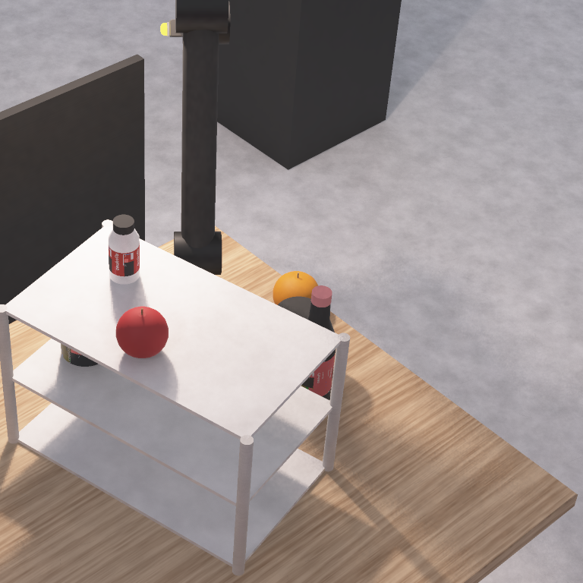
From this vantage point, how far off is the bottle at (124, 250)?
1.95 m

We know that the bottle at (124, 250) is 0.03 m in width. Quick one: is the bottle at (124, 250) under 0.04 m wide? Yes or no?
Yes

